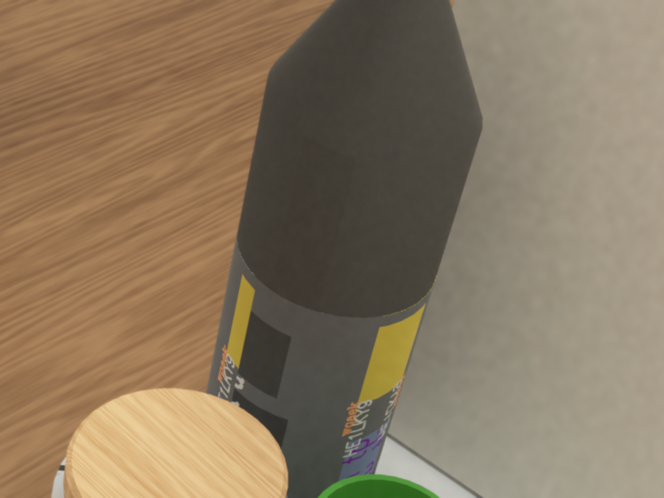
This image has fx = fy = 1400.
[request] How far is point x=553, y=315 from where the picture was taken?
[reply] ~0.64 m
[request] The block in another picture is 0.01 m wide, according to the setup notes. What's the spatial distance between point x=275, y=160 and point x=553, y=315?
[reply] ~0.168 m
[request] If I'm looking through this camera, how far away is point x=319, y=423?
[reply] ~0.608 m
